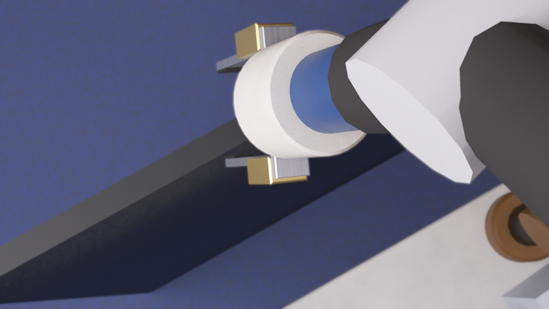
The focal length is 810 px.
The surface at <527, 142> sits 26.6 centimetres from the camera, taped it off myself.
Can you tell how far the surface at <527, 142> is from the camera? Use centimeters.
26.6
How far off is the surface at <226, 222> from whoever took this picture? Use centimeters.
122.5
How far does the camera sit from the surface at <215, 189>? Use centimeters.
85.2
